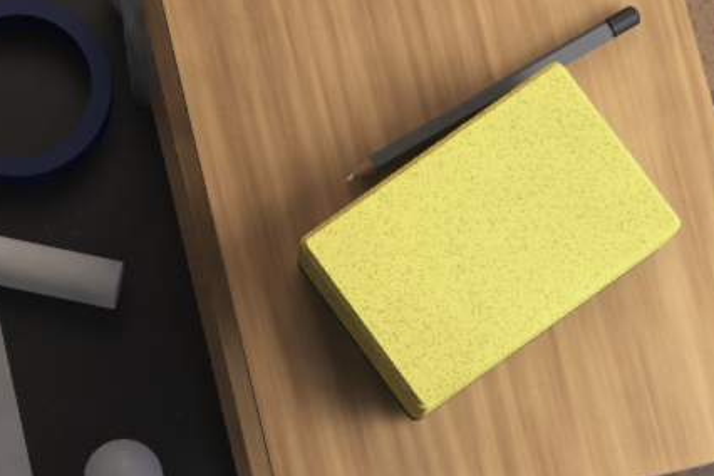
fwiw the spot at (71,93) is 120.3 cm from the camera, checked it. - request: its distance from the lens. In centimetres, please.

120.3 cm

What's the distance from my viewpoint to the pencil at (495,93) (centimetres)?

81.3 cm

